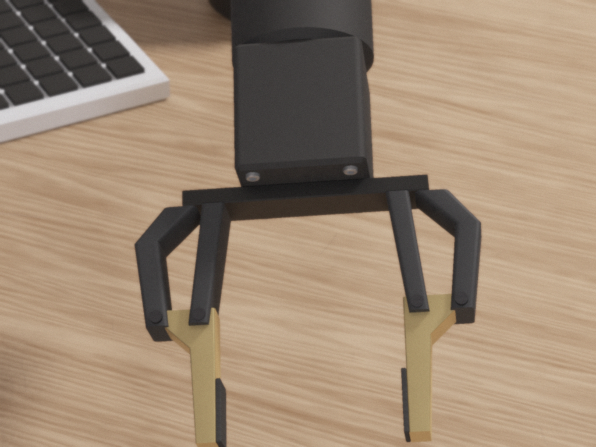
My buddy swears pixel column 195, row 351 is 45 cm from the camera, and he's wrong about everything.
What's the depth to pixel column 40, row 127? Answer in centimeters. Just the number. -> 92.2
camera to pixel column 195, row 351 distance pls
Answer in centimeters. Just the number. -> 61.3
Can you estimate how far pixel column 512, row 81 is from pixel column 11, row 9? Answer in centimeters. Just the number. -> 28
